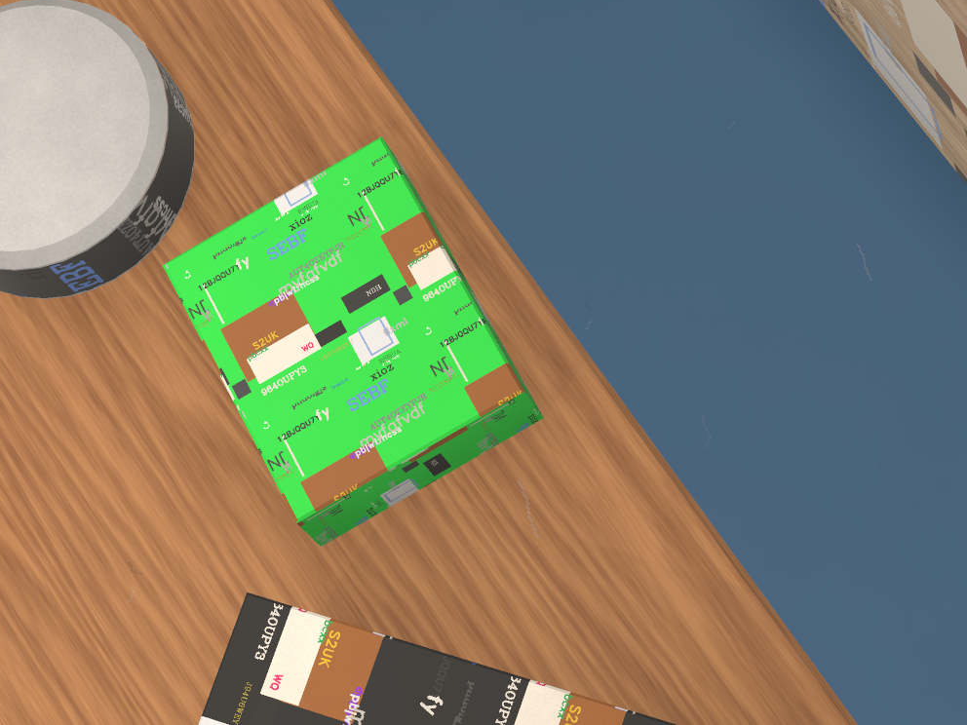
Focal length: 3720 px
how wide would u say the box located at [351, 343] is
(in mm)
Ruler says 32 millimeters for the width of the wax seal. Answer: Around 74 millimeters
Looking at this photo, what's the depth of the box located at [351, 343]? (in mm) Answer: Around 1045 millimeters
